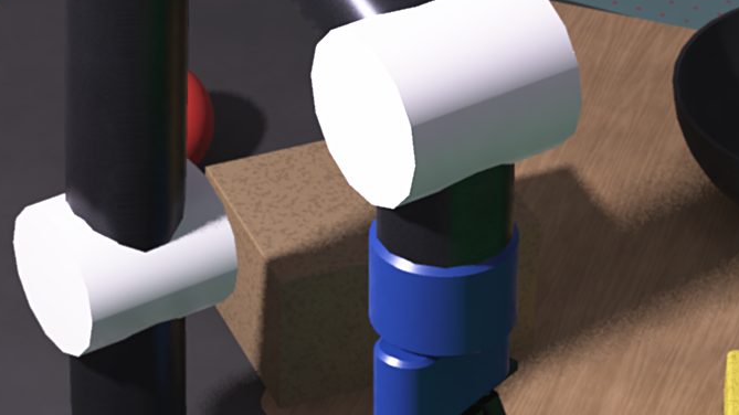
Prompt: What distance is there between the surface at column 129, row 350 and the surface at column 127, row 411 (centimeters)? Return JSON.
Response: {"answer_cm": 4}

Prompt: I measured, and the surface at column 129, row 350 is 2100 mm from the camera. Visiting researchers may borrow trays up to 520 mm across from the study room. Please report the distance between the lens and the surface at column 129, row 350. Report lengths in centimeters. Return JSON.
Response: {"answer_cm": 210}

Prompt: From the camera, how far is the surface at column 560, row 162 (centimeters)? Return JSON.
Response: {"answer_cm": 247}

